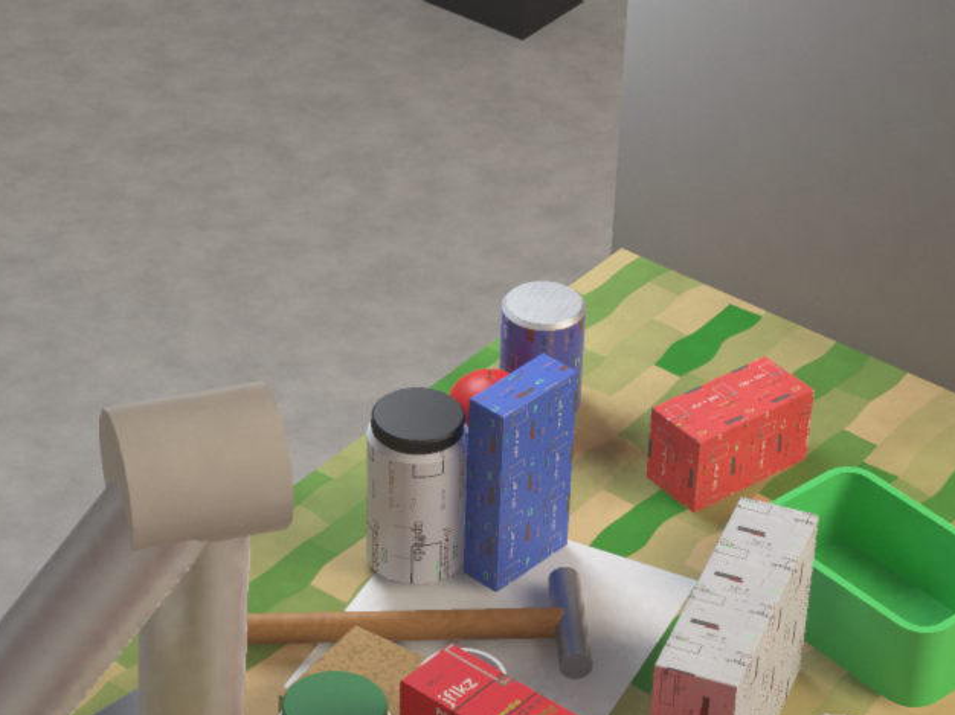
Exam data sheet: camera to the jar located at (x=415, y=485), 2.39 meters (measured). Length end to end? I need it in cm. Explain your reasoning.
Distance = 239.0 cm (from the question)
Edges: (417, 387), (417, 584)
Span in pixels = 584 - 387 = 197 px
Focal length ≈ 3060 px
True span = distance * span in pixels / focal length = 239.0 * 197 / 3060 = 15.4 cm
